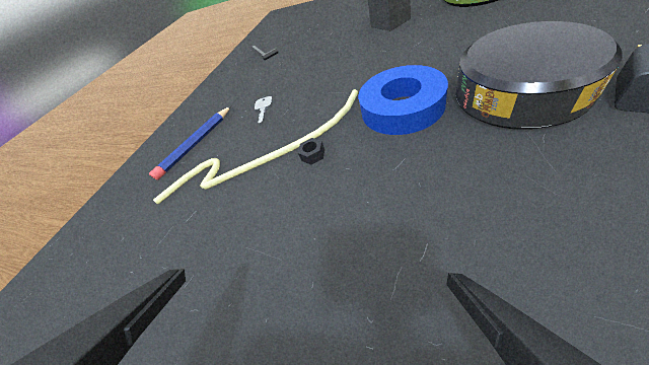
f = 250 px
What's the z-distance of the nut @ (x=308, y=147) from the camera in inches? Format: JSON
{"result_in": 8.4}
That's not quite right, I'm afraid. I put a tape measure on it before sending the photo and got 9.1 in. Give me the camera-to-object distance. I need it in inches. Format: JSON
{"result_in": 9.1}
